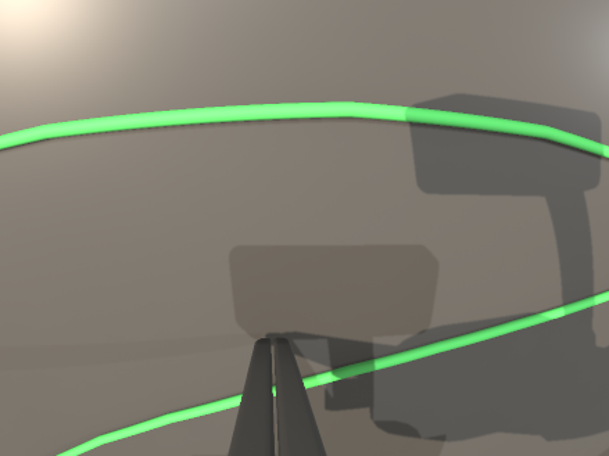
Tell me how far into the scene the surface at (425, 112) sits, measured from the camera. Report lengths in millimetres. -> 108 mm
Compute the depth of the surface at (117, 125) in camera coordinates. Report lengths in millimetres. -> 99 mm
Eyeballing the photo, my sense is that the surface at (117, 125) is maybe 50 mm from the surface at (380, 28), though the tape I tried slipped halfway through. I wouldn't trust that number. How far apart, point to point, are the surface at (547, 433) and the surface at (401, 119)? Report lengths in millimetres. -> 197 mm
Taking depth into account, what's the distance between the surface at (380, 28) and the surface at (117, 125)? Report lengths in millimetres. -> 73 mm
